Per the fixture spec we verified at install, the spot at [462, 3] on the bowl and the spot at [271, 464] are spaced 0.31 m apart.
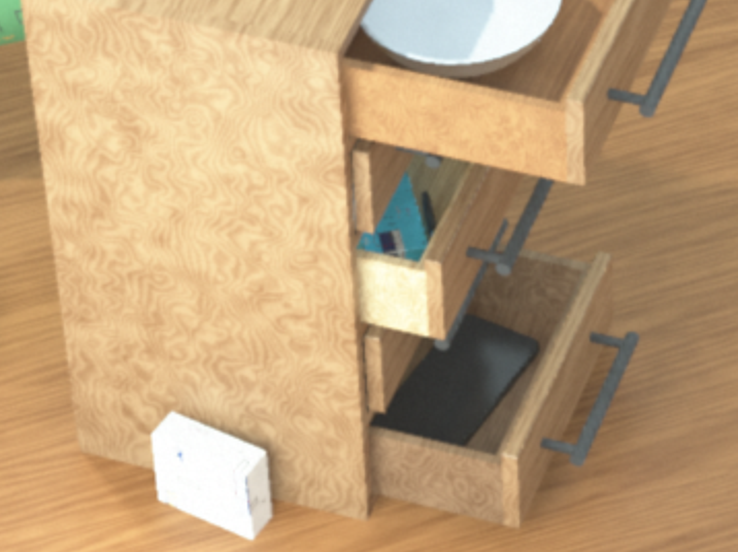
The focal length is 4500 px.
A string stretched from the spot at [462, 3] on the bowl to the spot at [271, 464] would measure 0.31 m.
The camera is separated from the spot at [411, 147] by 2.42 m.
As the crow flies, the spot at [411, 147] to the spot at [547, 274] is 0.3 m.
